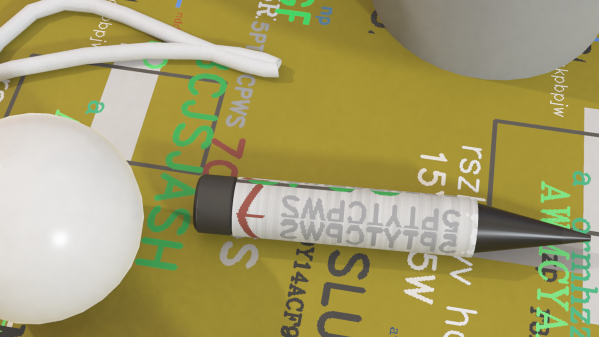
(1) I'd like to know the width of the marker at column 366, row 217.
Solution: 1.7 cm
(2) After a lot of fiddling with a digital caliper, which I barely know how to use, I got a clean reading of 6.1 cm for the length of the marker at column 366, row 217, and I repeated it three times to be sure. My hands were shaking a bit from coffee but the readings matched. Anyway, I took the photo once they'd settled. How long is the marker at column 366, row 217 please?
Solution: 6.1 cm
